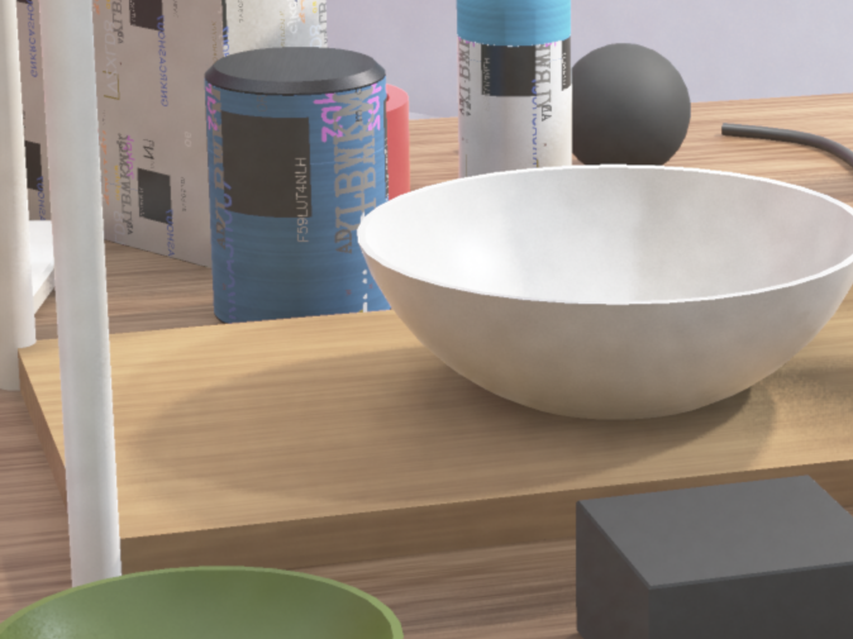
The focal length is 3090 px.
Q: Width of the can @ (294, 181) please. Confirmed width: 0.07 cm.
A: 0.07 cm can't be right. It looks like about 0.07 m.
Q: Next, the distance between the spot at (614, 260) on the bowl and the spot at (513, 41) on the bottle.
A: 0.17 m.
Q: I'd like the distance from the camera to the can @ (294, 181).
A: 1.25 m.
